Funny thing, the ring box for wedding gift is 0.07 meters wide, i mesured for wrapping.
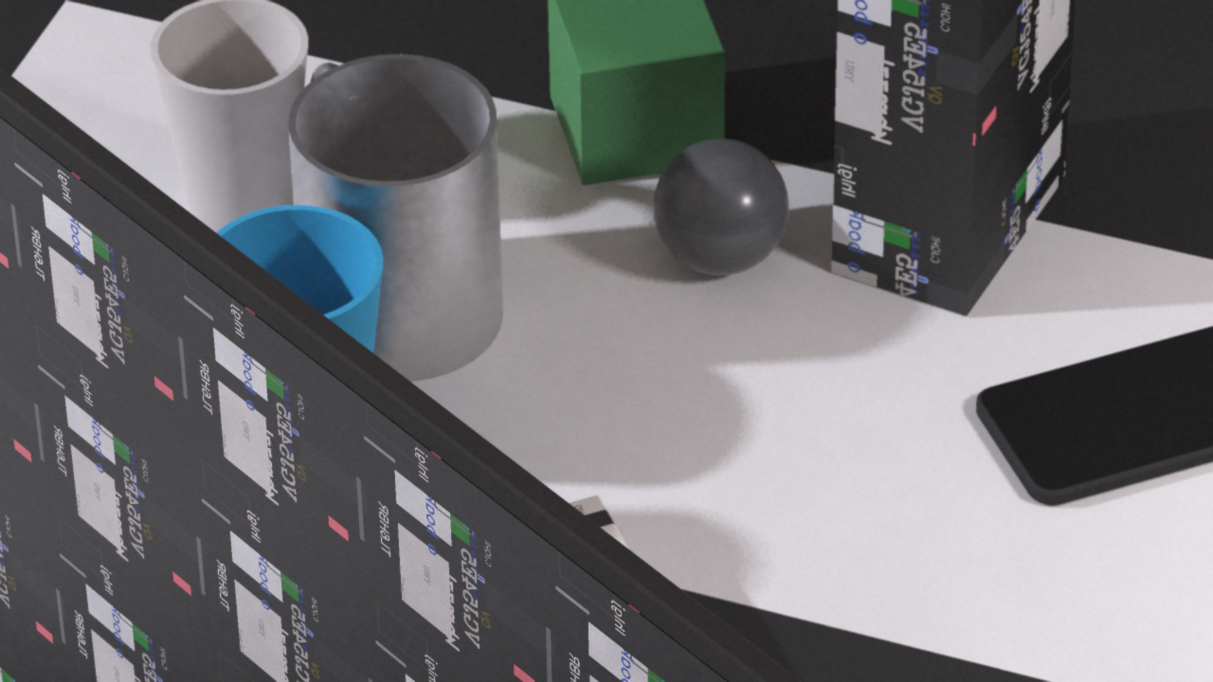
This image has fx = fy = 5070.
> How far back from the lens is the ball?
2.08 meters.
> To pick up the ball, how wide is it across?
0.06 meters.
